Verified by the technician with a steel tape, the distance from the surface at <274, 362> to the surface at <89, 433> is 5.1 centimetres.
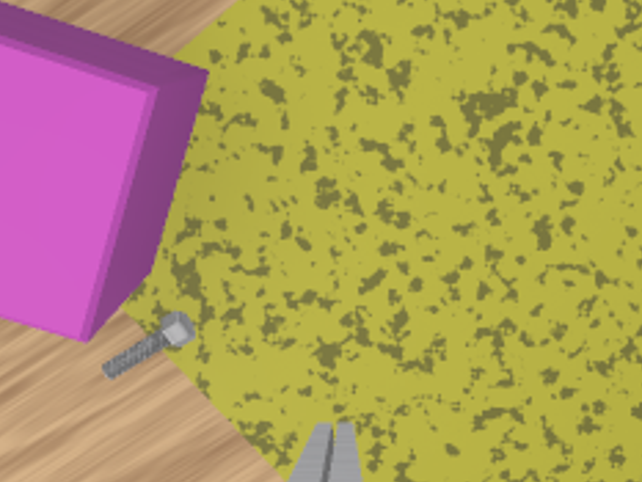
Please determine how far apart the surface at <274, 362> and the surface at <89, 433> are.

5.1 centimetres.

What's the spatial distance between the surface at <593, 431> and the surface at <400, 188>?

Approx. 8 centimetres.

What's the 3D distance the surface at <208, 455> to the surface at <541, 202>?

Approx. 10.6 centimetres.

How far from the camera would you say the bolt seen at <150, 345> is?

Approx. 21.8 centimetres.

